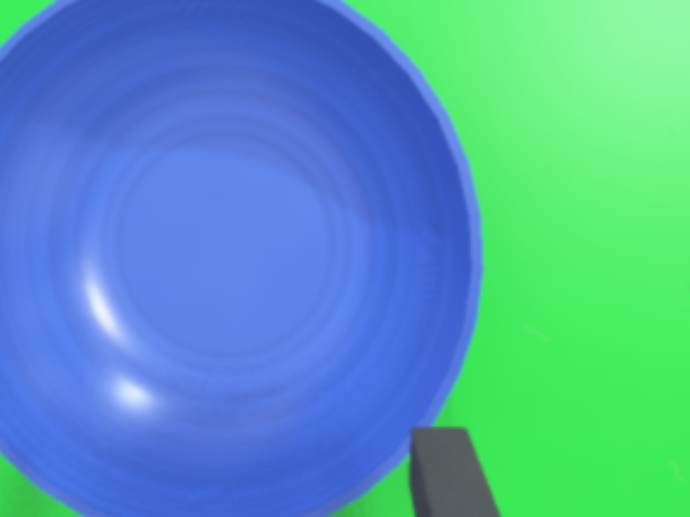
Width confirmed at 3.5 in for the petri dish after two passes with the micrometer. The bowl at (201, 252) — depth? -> Somewhere near 12.9 in.
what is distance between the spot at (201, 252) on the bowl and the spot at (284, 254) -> It's about 1 in.
